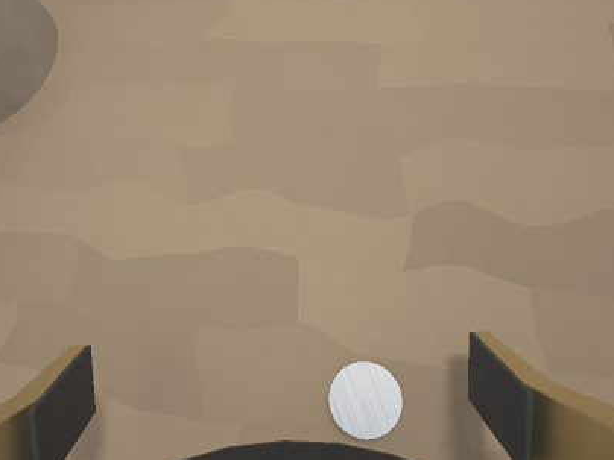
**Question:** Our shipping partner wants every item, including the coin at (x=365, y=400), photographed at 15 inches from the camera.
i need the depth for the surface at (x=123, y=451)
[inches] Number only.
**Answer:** 6.1

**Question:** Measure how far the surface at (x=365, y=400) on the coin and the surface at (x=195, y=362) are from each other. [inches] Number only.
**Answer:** 2

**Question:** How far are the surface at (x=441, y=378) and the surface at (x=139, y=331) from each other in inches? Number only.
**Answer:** 3.6

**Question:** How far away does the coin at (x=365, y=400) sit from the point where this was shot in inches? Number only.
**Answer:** 5.8

